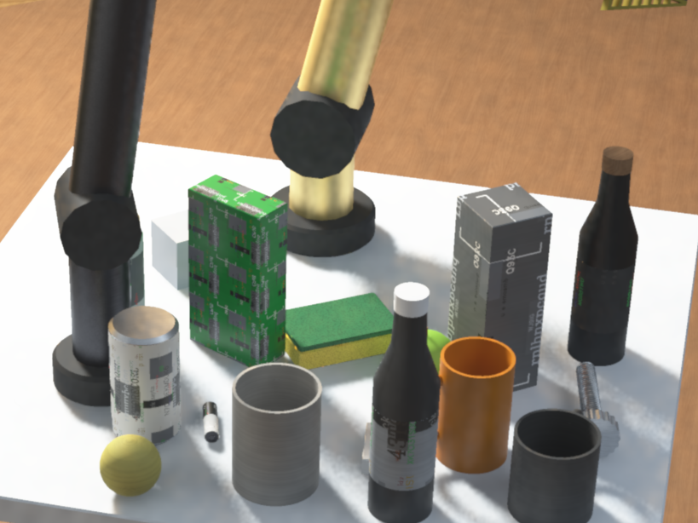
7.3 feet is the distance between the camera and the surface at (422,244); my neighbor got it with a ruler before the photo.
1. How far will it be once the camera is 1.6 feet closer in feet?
5.7 feet.
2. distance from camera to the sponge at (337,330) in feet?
~6.6 feet.
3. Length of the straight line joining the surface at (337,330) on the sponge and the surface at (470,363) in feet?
~0.6 feet.
